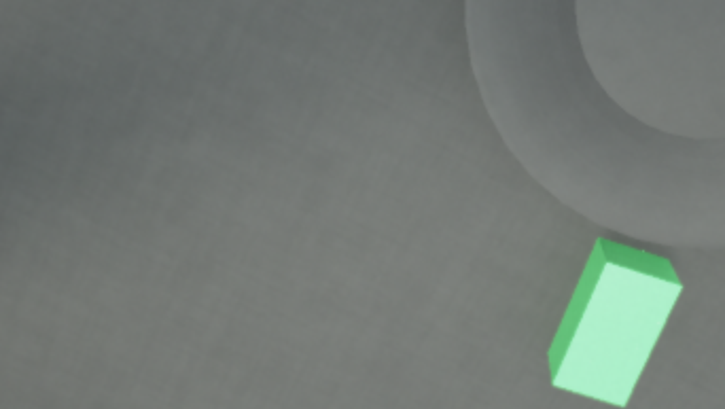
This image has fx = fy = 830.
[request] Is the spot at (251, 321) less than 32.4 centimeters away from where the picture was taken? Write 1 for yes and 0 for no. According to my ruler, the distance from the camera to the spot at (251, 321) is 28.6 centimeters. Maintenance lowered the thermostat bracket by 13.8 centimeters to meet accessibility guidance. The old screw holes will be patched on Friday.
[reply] 1
